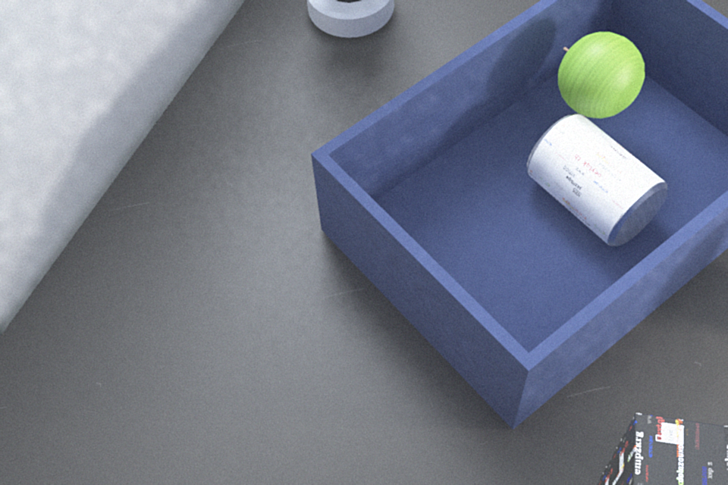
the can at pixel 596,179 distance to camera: 0.851 m
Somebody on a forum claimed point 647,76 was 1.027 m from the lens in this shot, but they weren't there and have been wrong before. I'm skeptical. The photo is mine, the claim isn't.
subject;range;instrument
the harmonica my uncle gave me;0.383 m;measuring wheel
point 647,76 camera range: 0.998 m
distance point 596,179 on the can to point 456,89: 0.151 m
